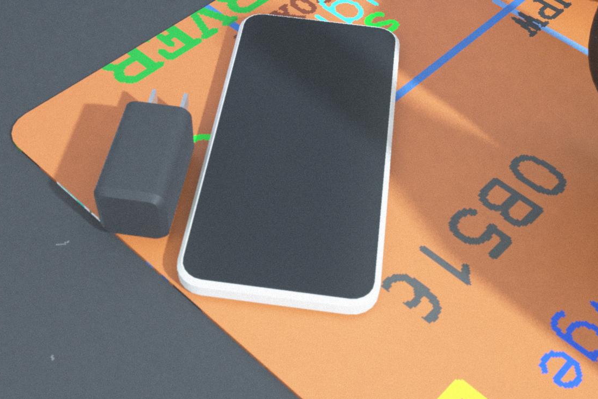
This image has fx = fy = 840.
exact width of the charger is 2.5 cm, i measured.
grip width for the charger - 2.5 cm
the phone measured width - 5.9 cm
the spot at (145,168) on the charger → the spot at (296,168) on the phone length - 5 cm
